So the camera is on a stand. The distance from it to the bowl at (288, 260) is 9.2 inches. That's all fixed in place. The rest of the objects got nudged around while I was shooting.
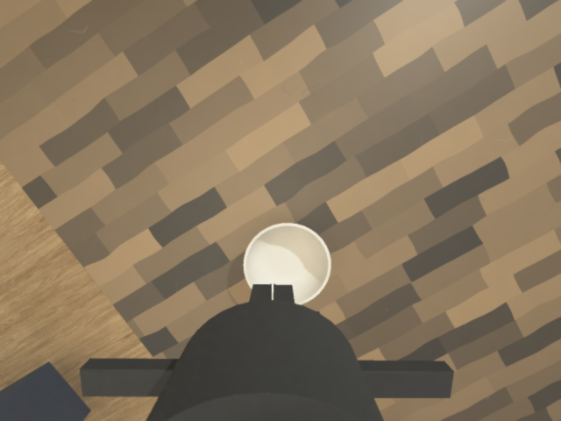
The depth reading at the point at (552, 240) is 9.2 inches.
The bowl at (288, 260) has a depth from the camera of 9.2 inches.
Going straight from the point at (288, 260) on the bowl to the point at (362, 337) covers 4.6 inches.
